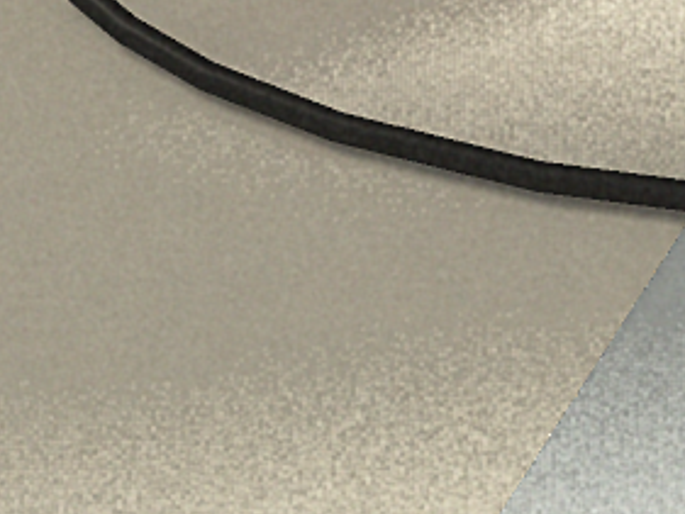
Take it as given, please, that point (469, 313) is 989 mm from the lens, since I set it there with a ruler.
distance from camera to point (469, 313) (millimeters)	989
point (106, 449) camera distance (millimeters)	975
